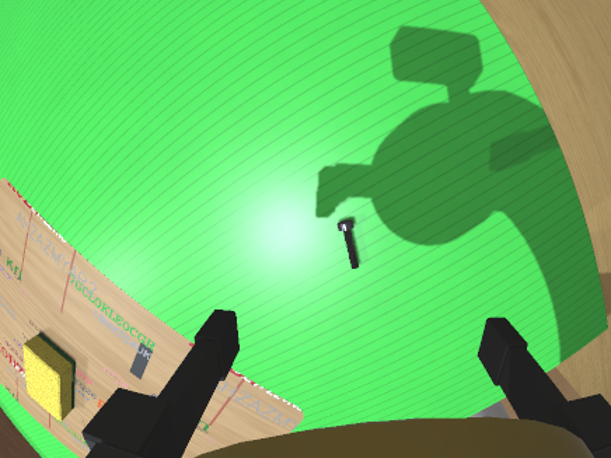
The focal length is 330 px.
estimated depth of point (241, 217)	246 mm
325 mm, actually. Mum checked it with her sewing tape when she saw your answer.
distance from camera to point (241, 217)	325 mm
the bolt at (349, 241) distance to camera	306 mm
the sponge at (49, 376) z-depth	369 mm
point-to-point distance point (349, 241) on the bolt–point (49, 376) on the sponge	485 mm
